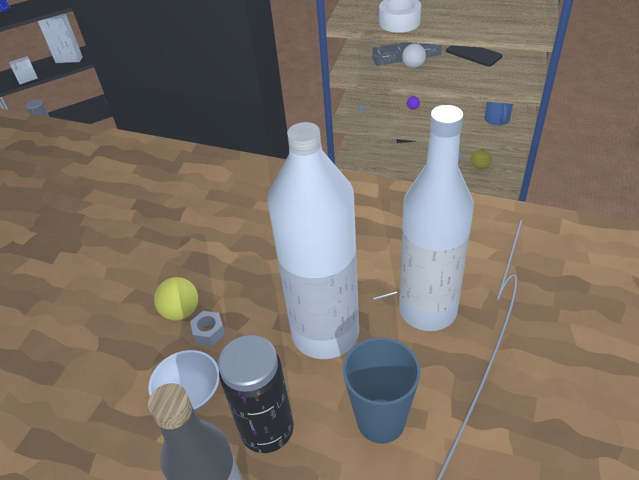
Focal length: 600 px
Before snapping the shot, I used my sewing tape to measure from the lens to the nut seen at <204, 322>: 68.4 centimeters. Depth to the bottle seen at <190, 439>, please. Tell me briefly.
The bottle seen at <190, 439> is at a depth of 41.7 centimeters.
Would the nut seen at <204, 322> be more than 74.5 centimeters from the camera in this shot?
no
